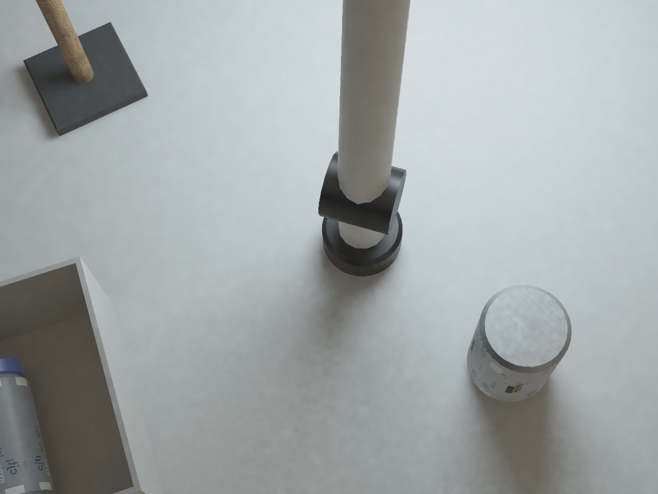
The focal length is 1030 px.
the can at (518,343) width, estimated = 2.8 inches
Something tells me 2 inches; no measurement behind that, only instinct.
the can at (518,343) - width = 2.8 inches
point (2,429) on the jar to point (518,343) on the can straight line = 16.9 inches
